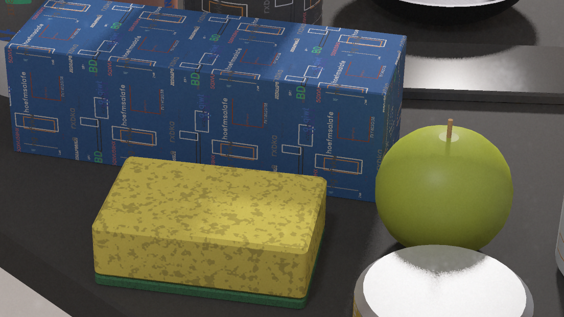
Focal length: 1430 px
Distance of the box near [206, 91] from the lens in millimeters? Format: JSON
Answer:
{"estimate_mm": 796}
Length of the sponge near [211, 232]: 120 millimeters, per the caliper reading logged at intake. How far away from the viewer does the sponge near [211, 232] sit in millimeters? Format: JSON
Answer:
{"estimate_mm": 730}
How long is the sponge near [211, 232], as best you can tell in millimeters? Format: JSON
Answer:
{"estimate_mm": 120}
